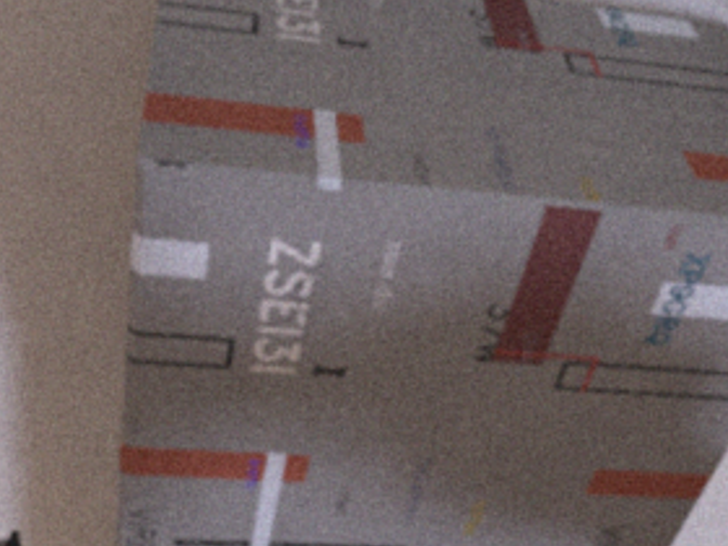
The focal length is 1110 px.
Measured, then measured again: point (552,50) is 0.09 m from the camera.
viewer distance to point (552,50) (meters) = 0.09
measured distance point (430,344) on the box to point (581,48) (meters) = 0.03
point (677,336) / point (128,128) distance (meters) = 0.05
